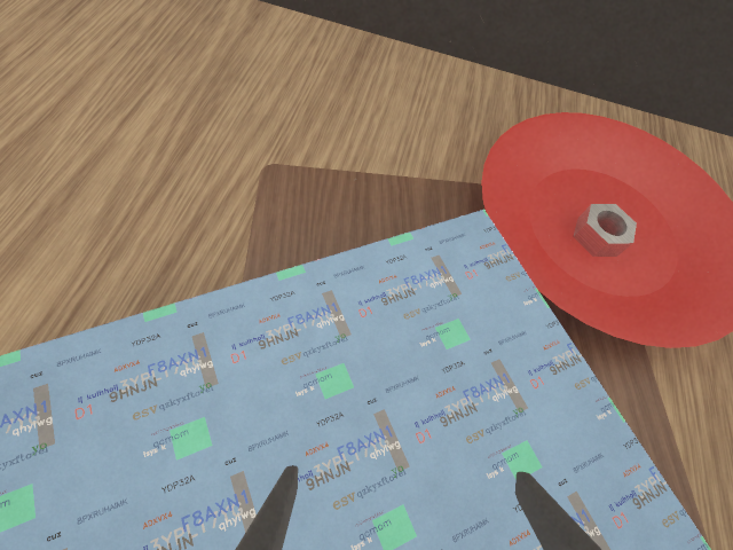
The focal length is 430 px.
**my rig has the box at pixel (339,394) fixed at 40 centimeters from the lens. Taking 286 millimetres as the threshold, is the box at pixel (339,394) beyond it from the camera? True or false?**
True.

